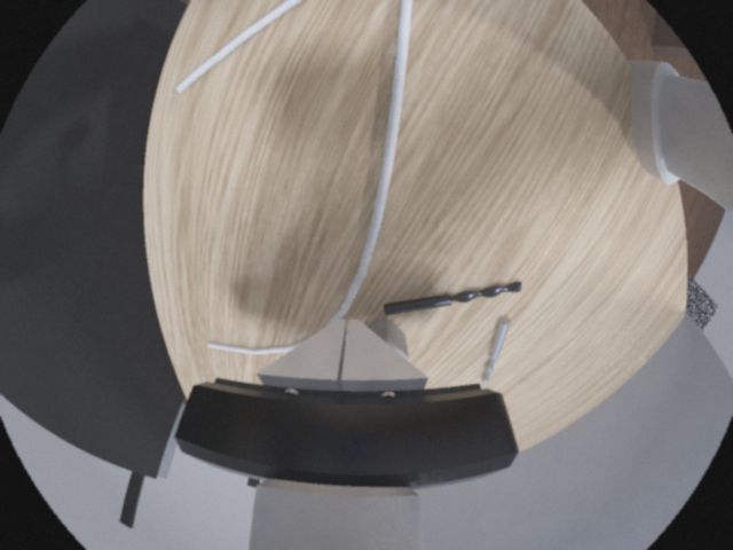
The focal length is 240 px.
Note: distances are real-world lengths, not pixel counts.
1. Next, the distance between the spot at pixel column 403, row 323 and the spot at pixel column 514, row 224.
A straight line from the spot at pixel column 403, row 323 to the spot at pixel column 514, row 224 would be 8.8 cm long.
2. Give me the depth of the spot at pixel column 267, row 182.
The distance from the camera to the spot at pixel column 267, row 182 is 9.9 cm.
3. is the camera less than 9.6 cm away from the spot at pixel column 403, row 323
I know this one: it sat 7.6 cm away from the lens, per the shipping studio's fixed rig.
Yes.
